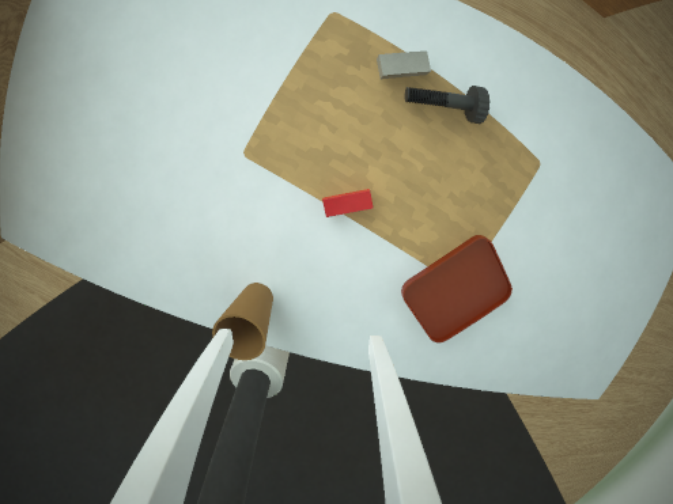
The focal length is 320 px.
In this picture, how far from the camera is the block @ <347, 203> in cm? 38.9 centimetres
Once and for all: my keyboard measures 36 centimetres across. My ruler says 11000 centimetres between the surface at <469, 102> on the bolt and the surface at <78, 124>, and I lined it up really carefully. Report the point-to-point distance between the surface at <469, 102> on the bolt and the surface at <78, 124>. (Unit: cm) 11000 centimetres can't be right. It looks like about 56.7 centimetres.
